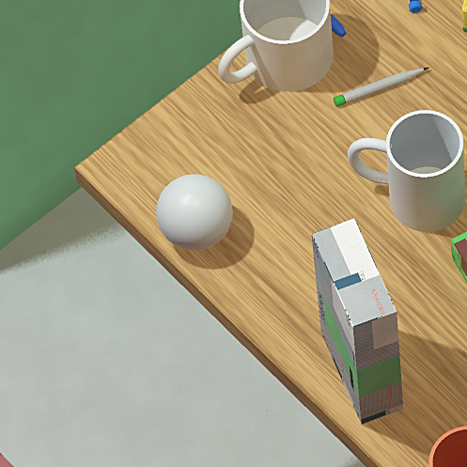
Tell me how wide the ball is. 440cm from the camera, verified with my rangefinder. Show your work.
Depth = 440.0 cm (as stated)
Edge pixels: (167, 239), (221, 185)
Apparent span = sqrt((221 - 167)**2 + (239 - 185)**2) = 76 px
Focal length ~ 4430 px
Real span = depth * apparent span / focal length = 440.0 * 76 / 4430 = 7.5 cm
